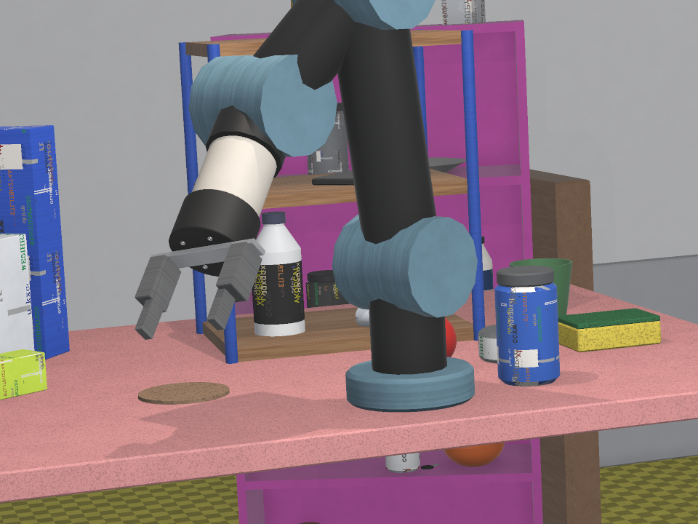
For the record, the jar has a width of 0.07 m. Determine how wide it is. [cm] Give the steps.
True size = 7.0 cm (as stated)
No estimate is needed, so the answer is 7.0 cm.
